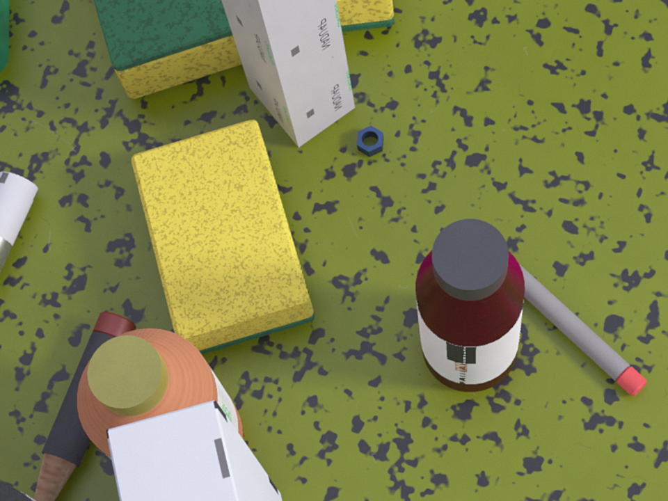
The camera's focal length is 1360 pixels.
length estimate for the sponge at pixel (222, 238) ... 103 millimeters
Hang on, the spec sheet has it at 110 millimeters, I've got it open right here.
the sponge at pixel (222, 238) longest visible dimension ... 110 millimeters
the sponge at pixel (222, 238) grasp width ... 69 millimeters
